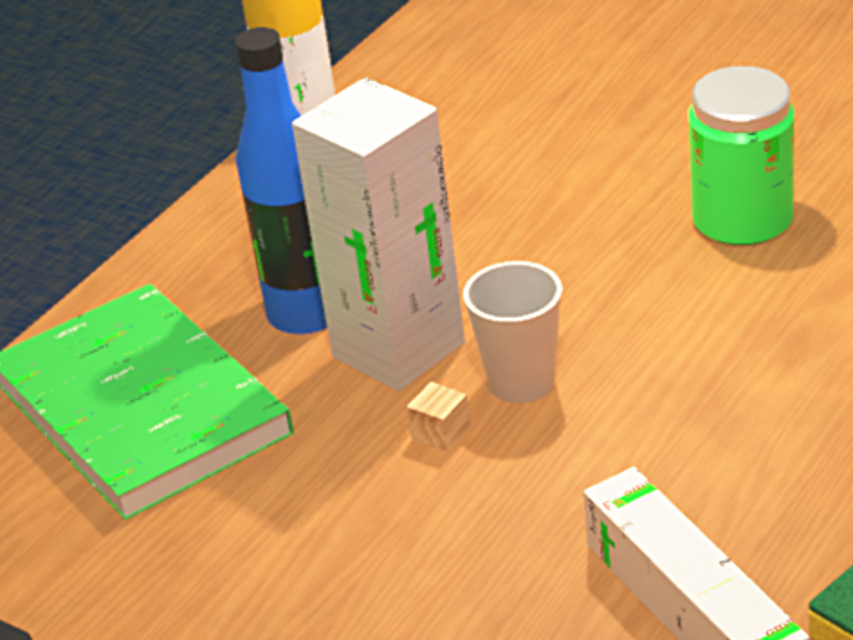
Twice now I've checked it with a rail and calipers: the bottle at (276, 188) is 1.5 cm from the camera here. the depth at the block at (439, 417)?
1.47 metres
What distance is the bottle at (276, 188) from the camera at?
About 1.5 metres, going by the photo. Is 1.5 cm a typo?
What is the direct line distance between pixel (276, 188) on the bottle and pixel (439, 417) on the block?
0.2 metres
